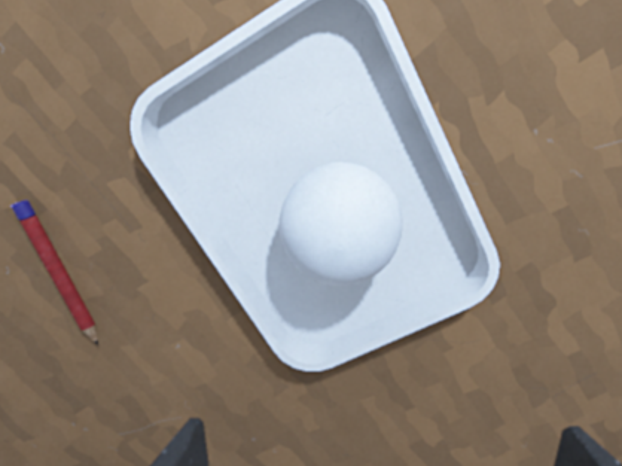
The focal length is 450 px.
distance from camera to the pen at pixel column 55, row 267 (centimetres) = 29.6
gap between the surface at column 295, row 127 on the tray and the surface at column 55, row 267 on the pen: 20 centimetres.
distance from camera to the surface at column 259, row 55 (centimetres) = 27.5
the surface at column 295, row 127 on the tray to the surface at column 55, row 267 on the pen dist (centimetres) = 20
